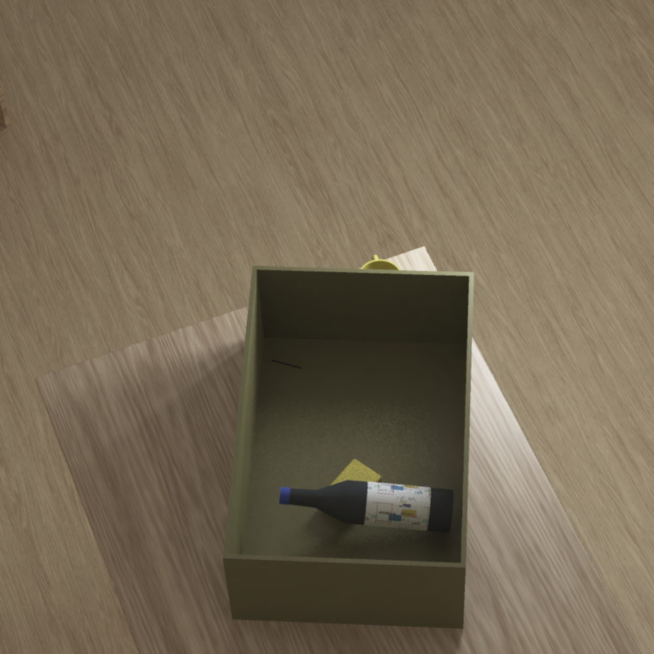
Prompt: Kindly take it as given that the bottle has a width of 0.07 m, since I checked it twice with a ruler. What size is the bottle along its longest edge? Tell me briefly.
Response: 0.28 m.

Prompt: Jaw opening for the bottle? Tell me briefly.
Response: 0.07 m wide.

